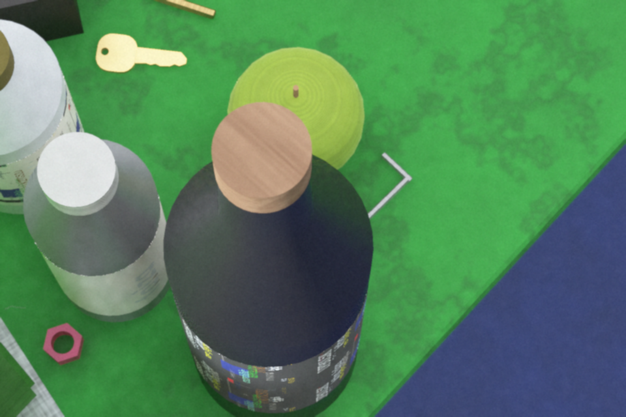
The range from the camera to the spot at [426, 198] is 83.6 centimeters.
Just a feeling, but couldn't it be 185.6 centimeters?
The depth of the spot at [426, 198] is 83.6 centimeters.
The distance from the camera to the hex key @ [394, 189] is 83.5 centimeters.
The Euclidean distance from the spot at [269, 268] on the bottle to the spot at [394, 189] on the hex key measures 25.1 centimeters.
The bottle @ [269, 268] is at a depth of 59.1 centimeters.
